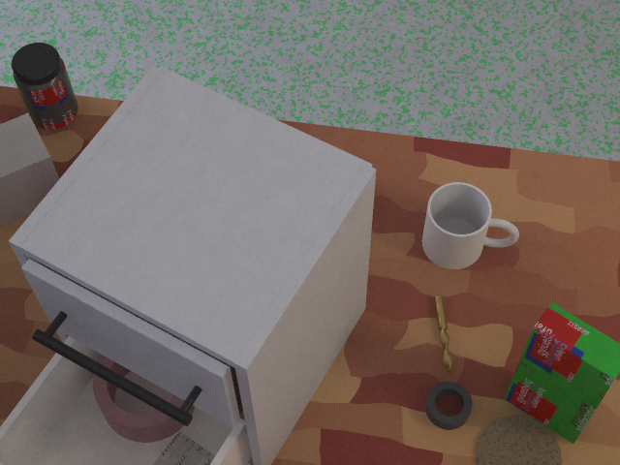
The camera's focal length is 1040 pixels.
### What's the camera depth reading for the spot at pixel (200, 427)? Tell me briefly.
1.121 m.

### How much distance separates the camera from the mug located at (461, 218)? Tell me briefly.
1.261 m or so.

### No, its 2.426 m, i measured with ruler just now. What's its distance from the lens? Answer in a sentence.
That's given as 2.426 m.

